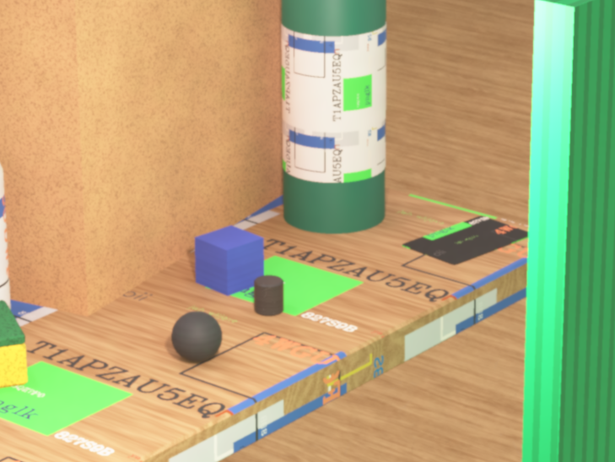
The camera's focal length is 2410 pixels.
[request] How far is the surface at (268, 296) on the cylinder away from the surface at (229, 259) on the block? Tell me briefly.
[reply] They're about 0.05 m apart.
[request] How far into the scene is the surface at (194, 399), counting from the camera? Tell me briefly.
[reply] It's roughly 1.5 m from the lens.
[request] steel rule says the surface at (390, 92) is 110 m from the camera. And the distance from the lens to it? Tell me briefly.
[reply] It looks closer to 4.37 m, so I'd double-check that 110 m.
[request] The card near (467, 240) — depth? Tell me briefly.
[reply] 1.75 m.
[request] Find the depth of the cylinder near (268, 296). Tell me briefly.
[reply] Maybe 1.62 m.
